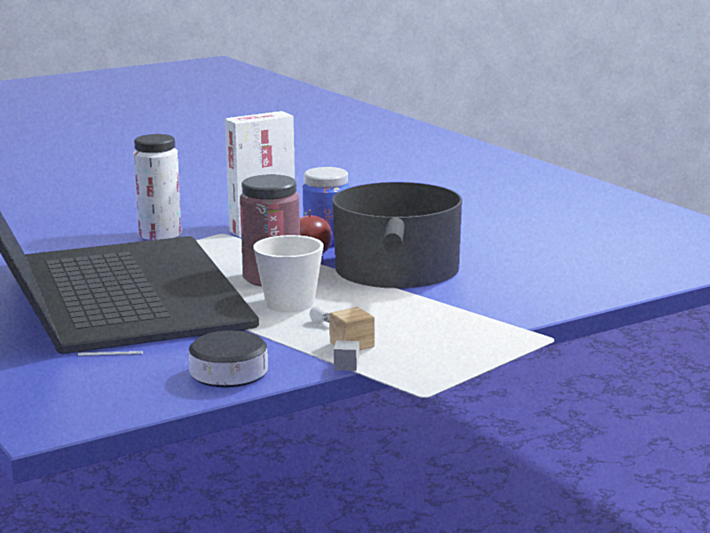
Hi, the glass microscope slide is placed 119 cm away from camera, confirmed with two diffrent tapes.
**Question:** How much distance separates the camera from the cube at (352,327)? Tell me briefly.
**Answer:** Its depth is about 156 cm.

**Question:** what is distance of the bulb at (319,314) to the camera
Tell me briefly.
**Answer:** Depth: 164 cm.

